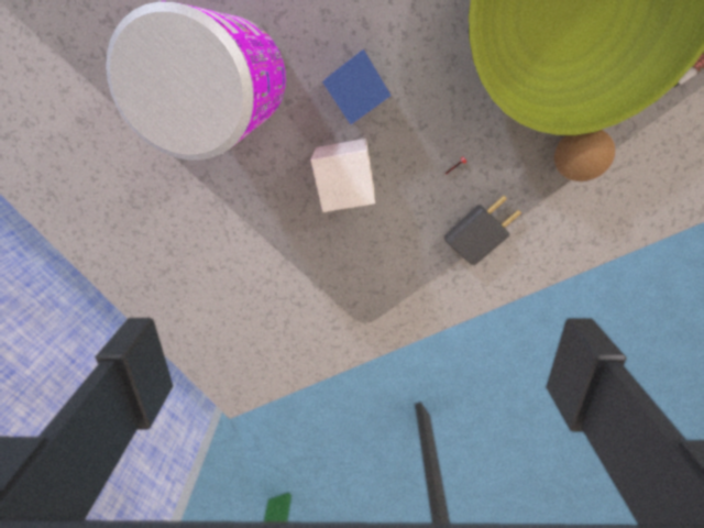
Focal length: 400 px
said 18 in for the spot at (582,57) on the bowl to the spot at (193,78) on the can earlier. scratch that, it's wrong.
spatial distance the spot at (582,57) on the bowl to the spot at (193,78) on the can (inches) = 10.3
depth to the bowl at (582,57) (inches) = 11.2
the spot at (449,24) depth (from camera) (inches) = 11
